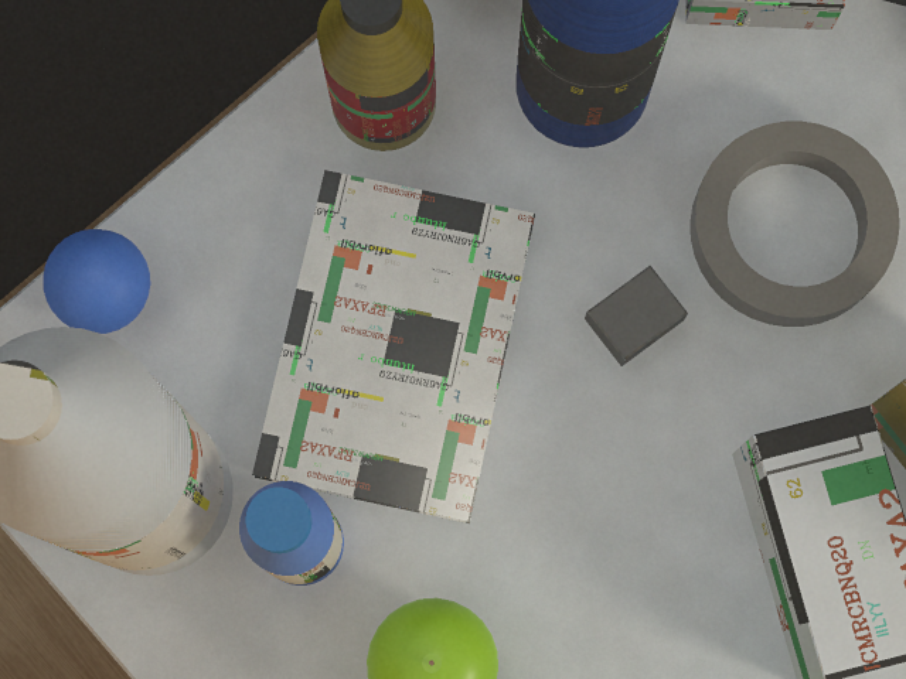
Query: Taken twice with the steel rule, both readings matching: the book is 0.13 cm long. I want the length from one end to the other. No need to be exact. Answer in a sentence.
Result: It looks closer to 17 cm, so I'd double-check that 0.13 cm.
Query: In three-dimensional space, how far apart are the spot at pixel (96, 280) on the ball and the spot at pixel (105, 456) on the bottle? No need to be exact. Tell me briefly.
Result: 24 cm or so.
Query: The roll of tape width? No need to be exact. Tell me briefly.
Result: Probably around 11 cm.
